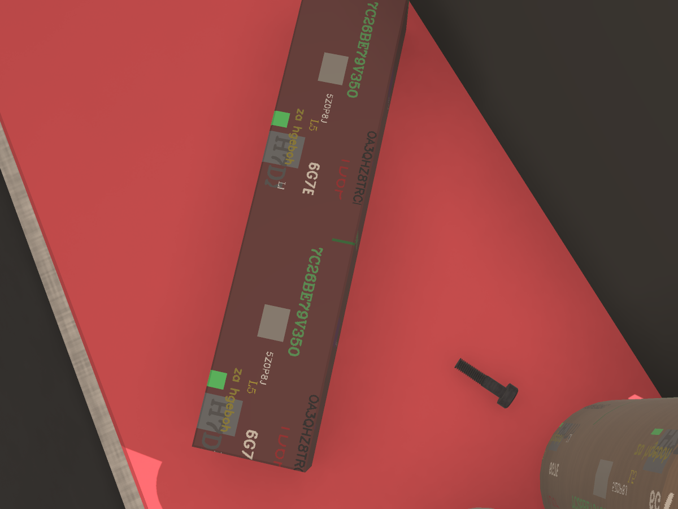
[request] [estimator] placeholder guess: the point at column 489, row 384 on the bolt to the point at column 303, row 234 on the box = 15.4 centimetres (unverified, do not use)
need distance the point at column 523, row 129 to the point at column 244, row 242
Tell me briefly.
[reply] 11.5 centimetres or so.
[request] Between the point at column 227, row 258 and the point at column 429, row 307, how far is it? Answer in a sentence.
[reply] I get 8.6 centimetres.
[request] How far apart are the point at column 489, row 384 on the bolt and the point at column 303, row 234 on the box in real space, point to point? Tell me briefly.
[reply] Close to 9.4 centimetres.
